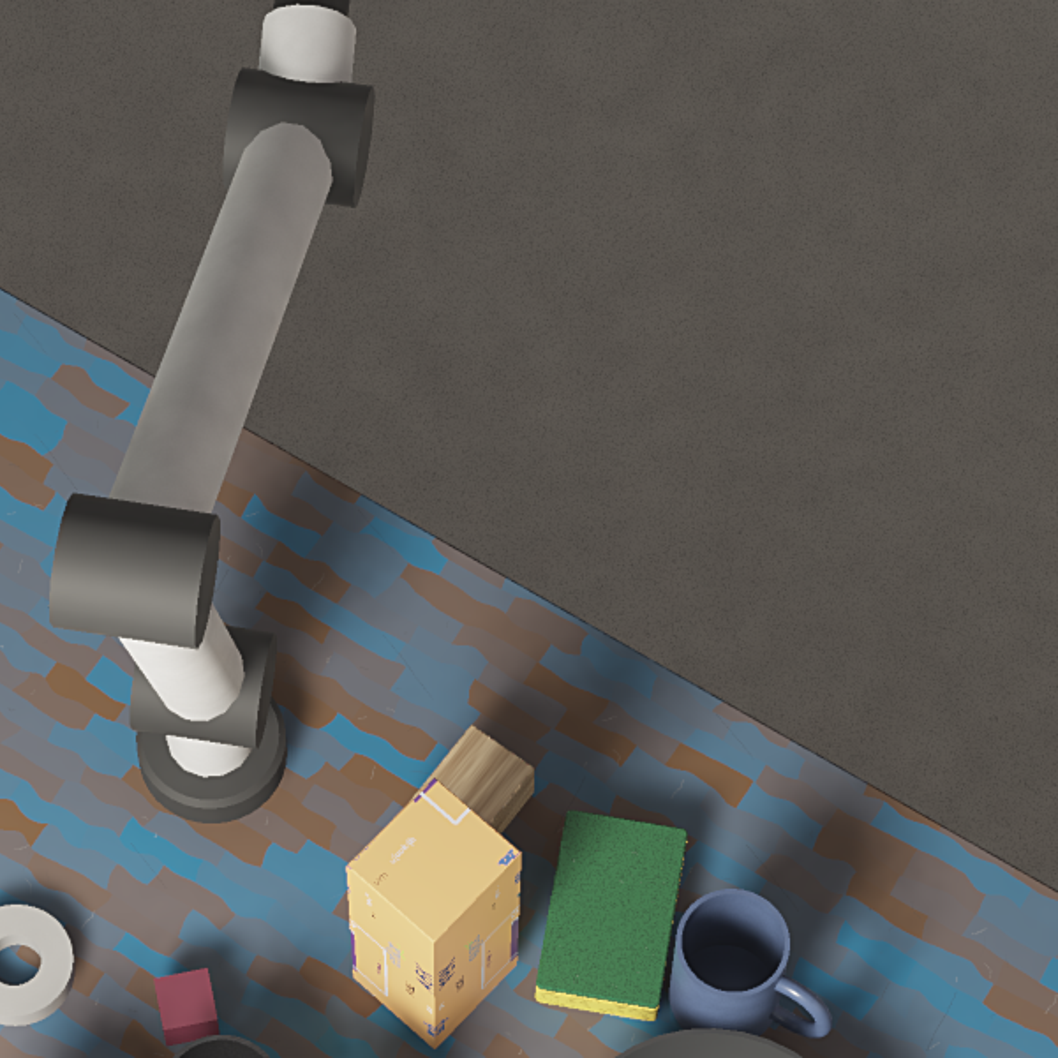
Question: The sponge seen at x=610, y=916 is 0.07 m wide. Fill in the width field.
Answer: The width across the sponge seen at x=610, y=916 works out to 0.07 m.

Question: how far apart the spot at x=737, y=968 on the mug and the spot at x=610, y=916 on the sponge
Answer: Between the spot at x=737, y=968 on the mug and the spot at x=610, y=916 on the sponge, the distance is 0.08 m.

